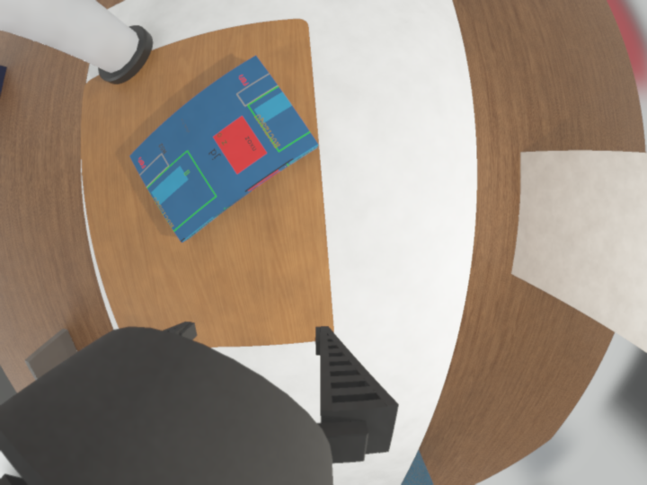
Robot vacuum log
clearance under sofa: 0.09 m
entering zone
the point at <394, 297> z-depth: 0.32 m.
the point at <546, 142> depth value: 0.98 m.
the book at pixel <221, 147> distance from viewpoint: 0.24 m.
